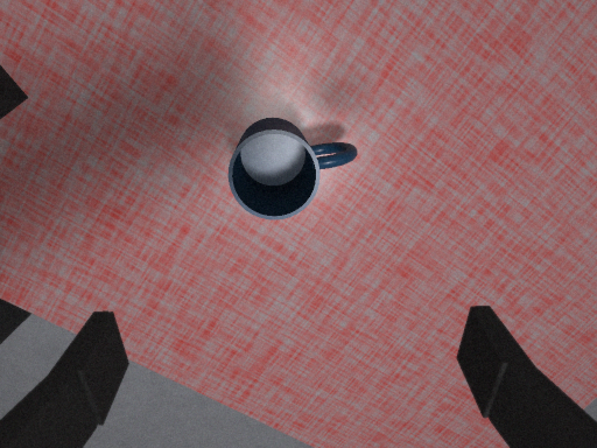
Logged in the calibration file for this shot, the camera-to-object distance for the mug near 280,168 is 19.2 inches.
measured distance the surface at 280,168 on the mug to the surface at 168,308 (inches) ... 9.5
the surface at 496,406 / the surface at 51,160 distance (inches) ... 19.9
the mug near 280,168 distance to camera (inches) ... 19.2
